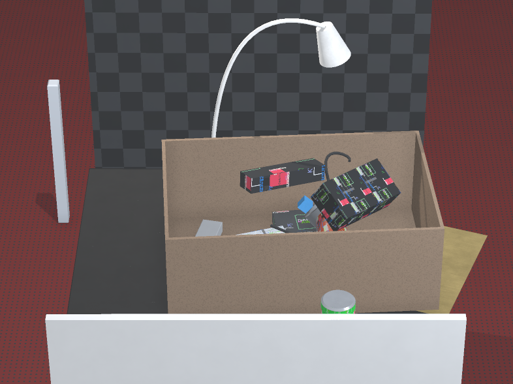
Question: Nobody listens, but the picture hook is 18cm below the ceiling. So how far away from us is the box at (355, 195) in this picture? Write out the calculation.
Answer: True size ≈ 18.5 cm
Edge pixels: (319, 211), (390, 177)
Size in the image = sqrt((390 - 319)^2 + (211 - 177)^2) = 79 px
Focal length ≈ 1740 px
Depth = focal length * true size / size in the image = 1740 * 18.5 / 79 = 407.5 cm
